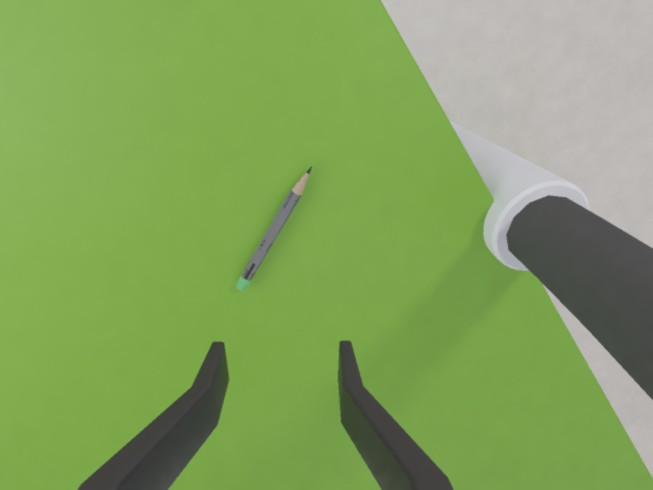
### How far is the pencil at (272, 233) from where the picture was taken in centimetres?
32.9 cm

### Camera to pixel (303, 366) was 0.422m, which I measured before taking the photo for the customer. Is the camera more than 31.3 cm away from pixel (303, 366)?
Yes

